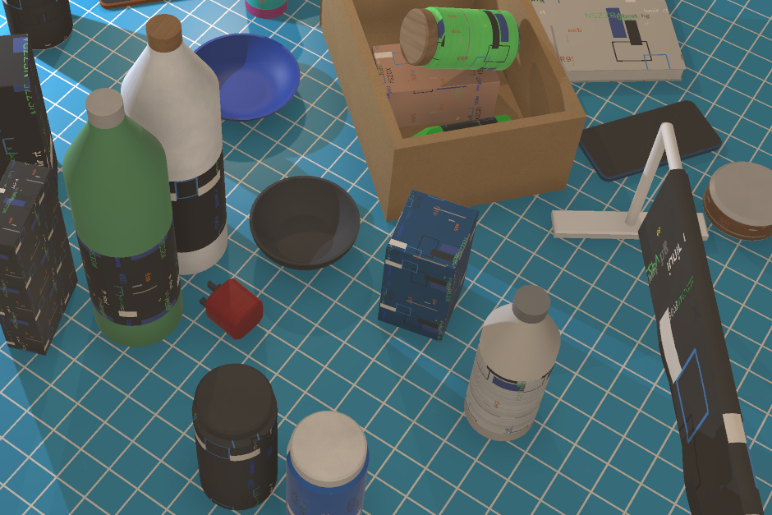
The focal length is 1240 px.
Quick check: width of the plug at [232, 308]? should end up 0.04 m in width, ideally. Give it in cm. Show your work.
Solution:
Depth ~ 120.5 cm
Edges: (216, 323), (245, 288)
Size in the image = sqrt((245 - 216)**2 + (323 - 288)**2) = 45 px
True size = depth * size in the image / focal length = 120.5 * 45 / 1240 = 4.4 cm
